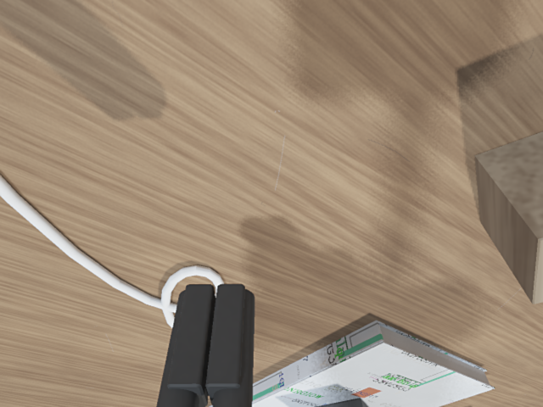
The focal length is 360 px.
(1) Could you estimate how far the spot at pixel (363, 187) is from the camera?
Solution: 14.8 cm.
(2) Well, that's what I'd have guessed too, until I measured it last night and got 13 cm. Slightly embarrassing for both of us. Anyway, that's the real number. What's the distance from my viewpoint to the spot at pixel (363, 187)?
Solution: 13 cm.
